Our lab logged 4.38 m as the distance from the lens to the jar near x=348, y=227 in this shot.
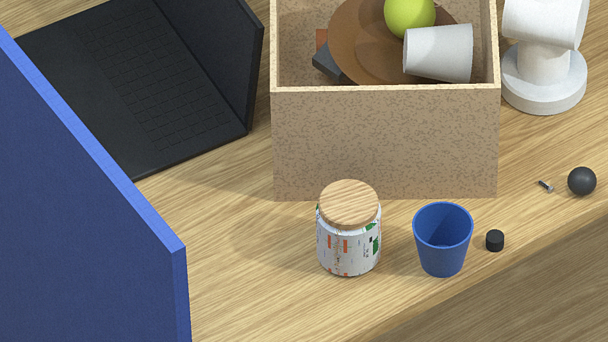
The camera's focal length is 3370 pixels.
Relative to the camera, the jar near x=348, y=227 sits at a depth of 4.38 m.
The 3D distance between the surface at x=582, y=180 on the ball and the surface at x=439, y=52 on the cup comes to 0.26 m.
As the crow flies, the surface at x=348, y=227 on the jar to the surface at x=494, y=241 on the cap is 0.21 m.
